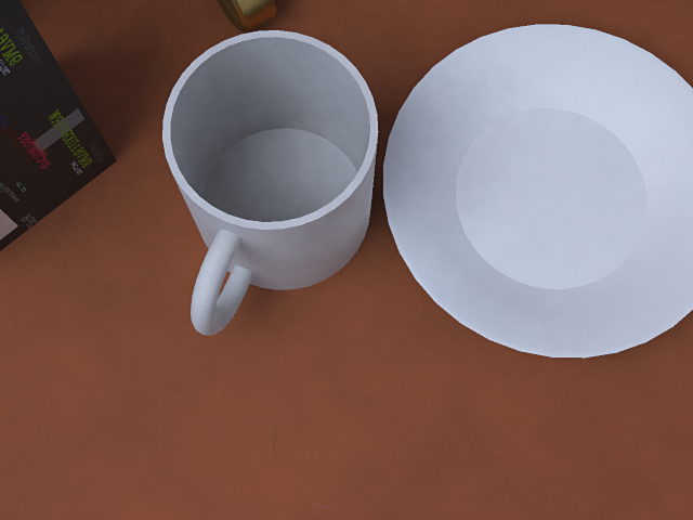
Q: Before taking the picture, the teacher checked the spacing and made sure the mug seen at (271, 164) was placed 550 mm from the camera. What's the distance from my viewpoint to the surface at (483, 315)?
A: ~508 mm
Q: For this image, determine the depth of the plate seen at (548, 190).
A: ~547 mm
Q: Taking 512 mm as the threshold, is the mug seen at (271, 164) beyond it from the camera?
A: Yes
